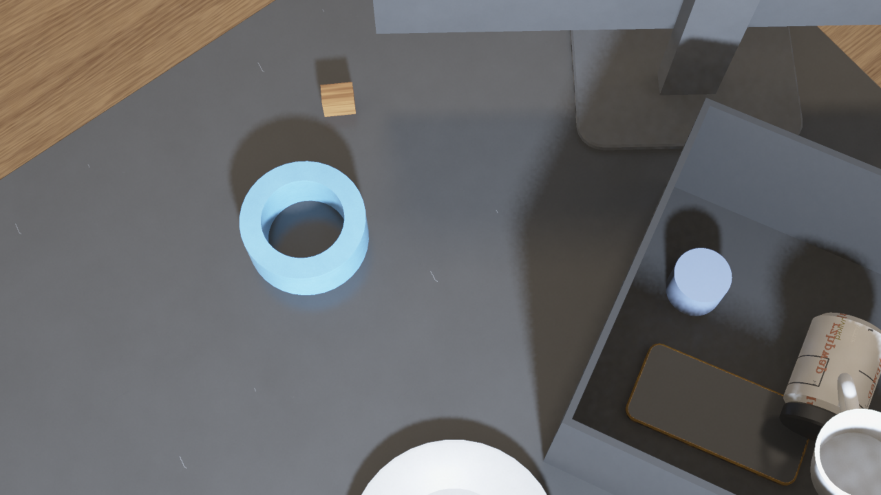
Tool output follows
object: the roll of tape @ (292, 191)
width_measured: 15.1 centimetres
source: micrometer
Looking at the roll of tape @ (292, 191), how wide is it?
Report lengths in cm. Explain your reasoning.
Actual size = 15.1 cm, as given
No estimate is needed, so the answer is 15.1 cm.
